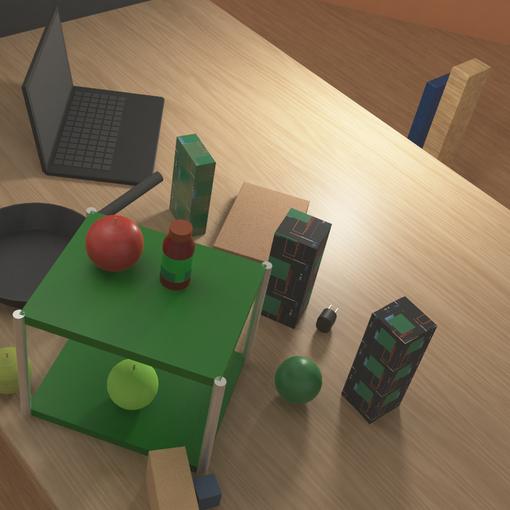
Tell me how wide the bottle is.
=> approximately 1.6 in
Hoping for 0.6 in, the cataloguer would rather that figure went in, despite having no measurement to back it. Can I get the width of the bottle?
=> approximately 1.6 in
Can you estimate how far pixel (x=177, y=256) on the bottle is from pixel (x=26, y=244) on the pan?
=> approximately 18.7 in
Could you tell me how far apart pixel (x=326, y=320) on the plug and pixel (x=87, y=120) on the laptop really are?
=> approximately 27.6 in
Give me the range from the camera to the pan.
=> approximately 55.3 in
